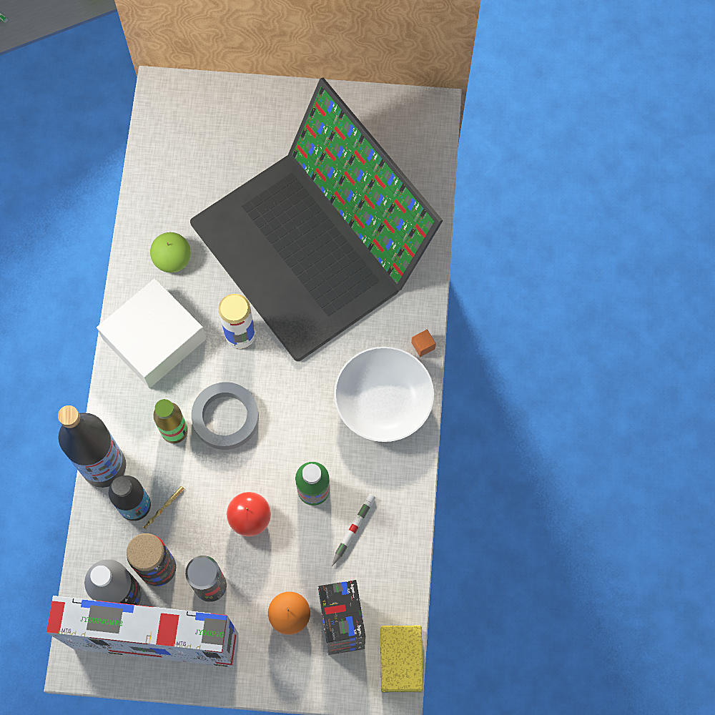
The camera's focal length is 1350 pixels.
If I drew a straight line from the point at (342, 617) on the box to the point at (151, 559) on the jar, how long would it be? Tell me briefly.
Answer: Around 0.31m.
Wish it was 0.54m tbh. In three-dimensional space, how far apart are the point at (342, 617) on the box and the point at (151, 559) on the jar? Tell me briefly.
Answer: Approximately 0.31m.
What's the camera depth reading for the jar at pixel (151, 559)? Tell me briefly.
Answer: It's roughly 2.07m from the lens.
